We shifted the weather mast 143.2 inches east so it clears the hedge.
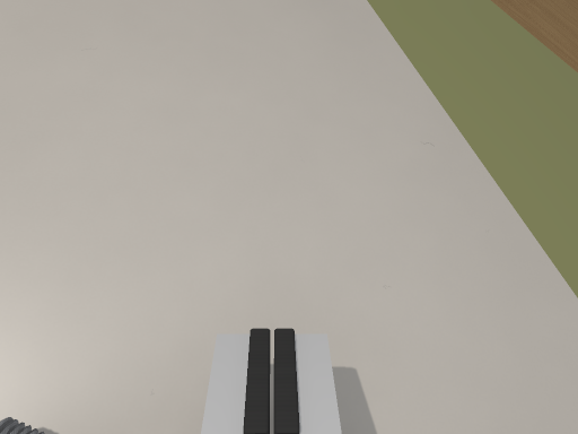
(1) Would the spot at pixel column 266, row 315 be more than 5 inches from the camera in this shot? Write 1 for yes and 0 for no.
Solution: 1
